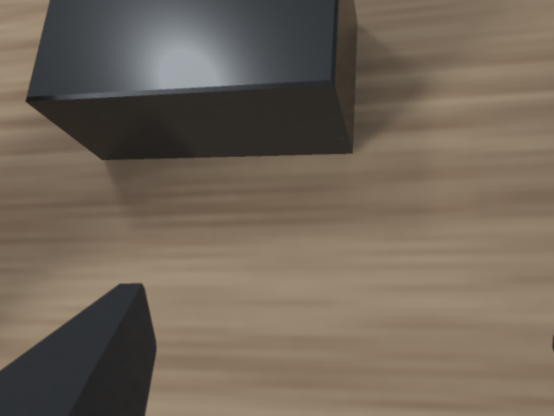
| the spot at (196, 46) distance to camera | 0.135m |
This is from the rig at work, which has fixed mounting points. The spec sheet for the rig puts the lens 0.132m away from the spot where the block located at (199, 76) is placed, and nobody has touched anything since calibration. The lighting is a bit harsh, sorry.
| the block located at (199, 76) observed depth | 0.132m |
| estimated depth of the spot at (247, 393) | 0.145m |
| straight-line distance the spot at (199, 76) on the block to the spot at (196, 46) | 0.009m |
